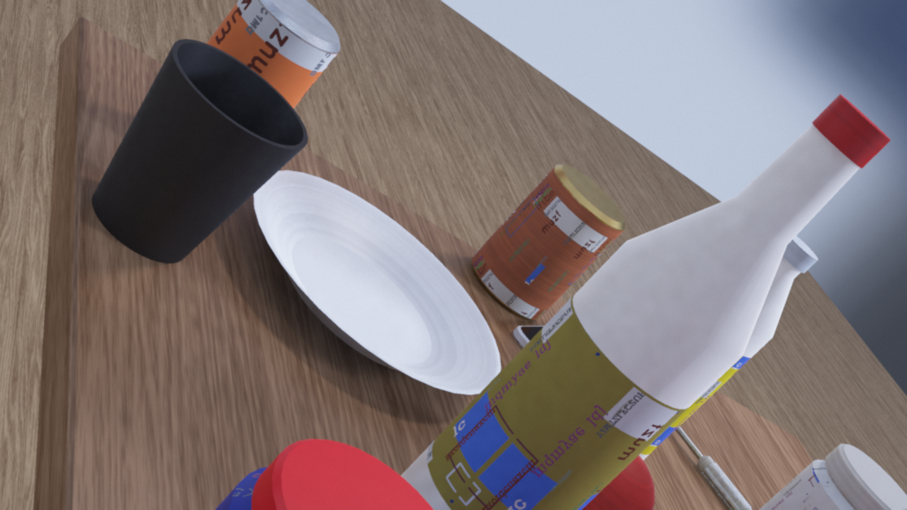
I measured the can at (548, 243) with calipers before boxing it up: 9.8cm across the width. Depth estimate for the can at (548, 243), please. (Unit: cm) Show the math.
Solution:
Real size ≈ 9.8 cm (given)
Endpoints: (514, 212), (580, 275)
Size in pixels = √((580 − 514)² + (275 − 212)²) = 91 px
Focal length ≈ 1230 px
Depth = focal length × real size ÷ size in pixels = 1230 × 9.8 ÷ 91 = 132.5 cm
